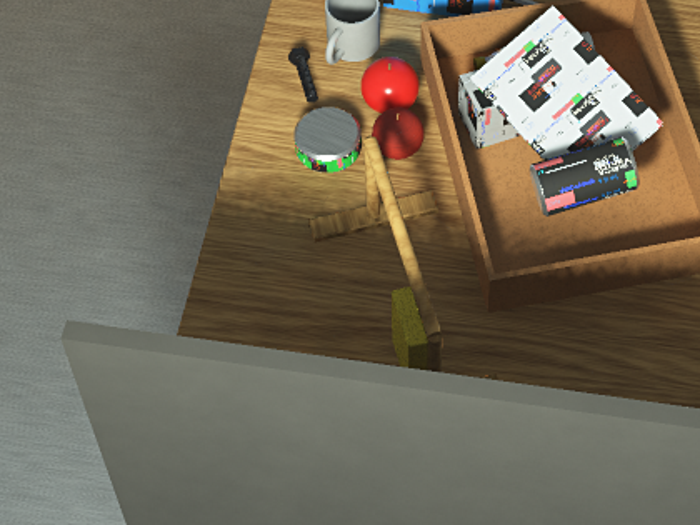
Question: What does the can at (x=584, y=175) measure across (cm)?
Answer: 7cm.

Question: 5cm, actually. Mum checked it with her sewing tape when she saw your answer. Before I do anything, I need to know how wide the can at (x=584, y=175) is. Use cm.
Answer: 5cm.

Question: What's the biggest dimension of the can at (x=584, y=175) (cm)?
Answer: 9cm.

